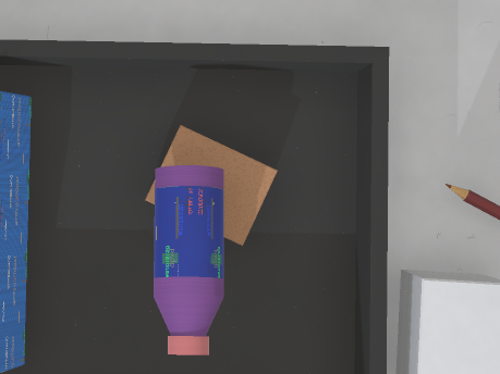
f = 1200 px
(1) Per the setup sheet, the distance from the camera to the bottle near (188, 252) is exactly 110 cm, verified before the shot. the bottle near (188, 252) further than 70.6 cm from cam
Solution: yes
